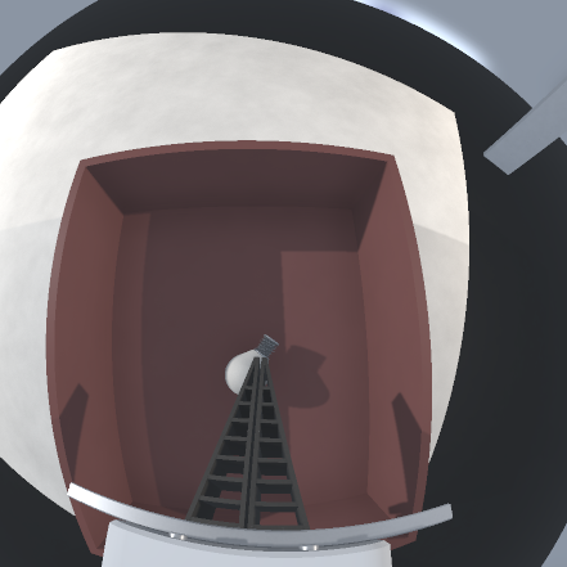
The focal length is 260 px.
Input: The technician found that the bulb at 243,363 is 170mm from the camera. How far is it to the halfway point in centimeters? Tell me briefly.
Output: That would be 8.5 centimetres.
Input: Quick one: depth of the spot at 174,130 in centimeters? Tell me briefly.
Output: The depth is 24.2 centimetres.
